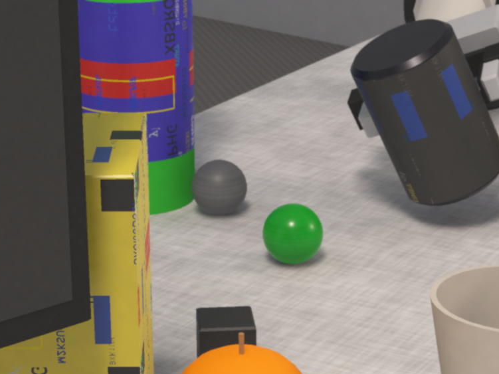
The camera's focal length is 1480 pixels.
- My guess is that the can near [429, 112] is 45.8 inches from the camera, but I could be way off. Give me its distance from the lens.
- about 38.4 inches
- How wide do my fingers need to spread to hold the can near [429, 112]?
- about 2.8 inches
